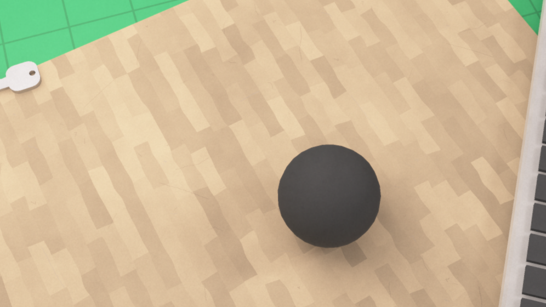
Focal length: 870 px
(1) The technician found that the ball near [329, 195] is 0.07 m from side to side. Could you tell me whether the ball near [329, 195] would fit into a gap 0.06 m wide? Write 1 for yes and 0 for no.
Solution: 0
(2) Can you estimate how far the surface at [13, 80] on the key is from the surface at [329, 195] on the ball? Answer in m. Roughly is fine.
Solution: Straight line: 0.29 m.
